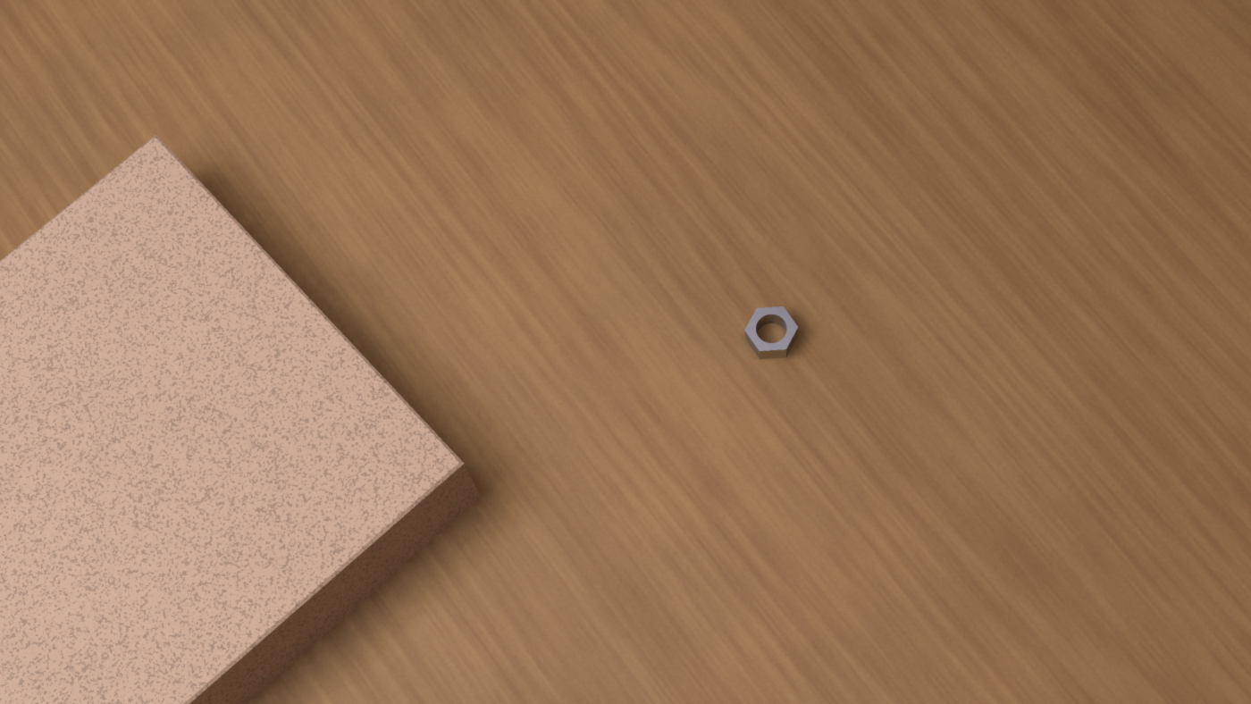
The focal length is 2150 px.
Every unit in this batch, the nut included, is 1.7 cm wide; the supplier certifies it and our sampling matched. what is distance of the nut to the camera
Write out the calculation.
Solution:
True size ≈ 1.7 cm (your figure)
Endpoints: (745, 334), (797, 331)
Size in pixels = √((797 − 745)² + (334 − 331)²) = 52 px
Depth = focal length × true size / size in pixels = 2150 × 1.7 / 52 = 70.3 cm
